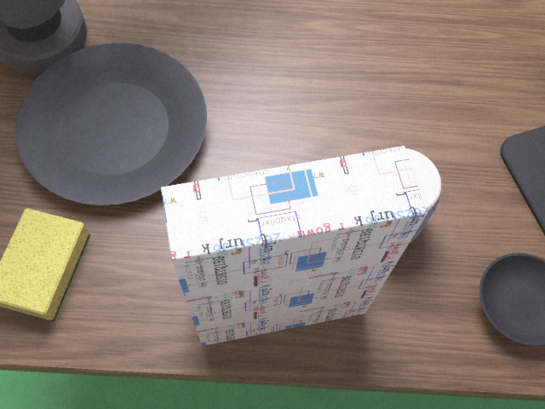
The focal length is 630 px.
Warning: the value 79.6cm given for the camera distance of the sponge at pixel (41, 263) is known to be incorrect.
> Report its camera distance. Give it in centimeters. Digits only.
69.5
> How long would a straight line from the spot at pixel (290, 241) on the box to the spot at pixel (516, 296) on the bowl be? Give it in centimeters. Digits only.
39.1
